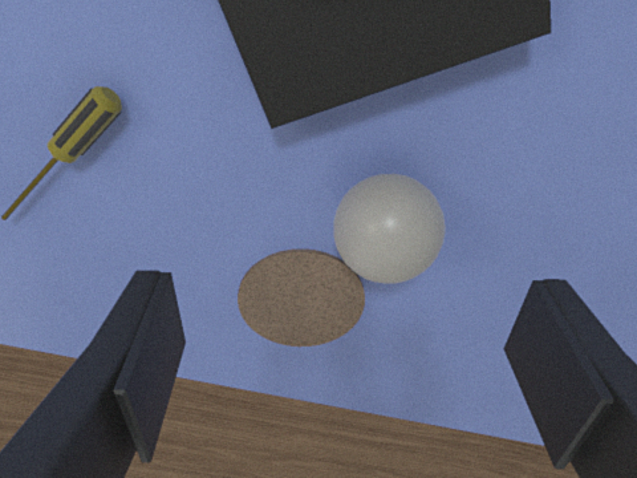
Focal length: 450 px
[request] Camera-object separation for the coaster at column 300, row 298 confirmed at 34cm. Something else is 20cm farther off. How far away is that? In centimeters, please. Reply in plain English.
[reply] It works out to 54cm.
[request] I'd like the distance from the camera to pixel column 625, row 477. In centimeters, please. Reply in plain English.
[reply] Depth: 7.1cm.
